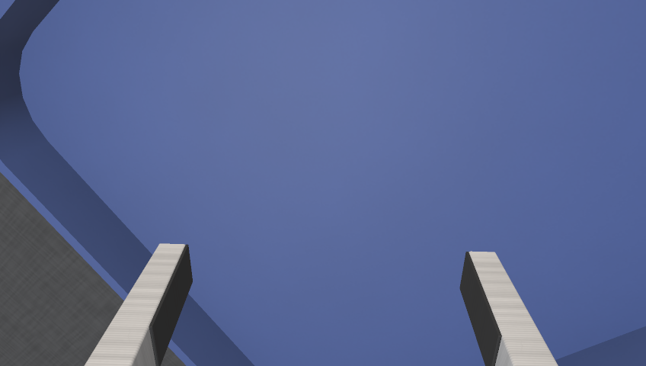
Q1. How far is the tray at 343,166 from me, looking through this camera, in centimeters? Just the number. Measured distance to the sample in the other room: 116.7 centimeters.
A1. 16.5

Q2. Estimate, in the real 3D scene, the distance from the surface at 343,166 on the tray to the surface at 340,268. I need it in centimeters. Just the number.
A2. 3.8

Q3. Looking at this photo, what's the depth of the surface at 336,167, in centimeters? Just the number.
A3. 16.6

